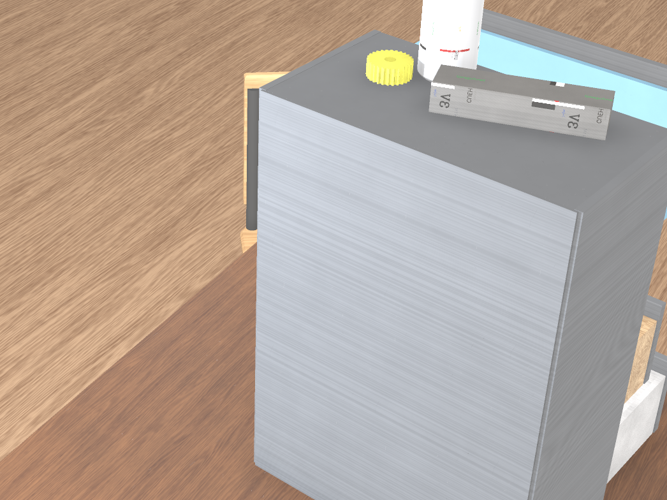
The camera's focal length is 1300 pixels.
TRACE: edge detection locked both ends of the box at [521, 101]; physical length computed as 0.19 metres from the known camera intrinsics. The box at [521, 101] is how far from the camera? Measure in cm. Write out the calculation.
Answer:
Physical span = 19.0 cm, as given
Edge pixels: (431, 86), (610, 115)
Span in the image = √((610 - 431)² + (115 - 86)²) = 181 px
Depth = focal length × physical span / span in the image = 1300 × 19.0 / 181 = 136.5 cm
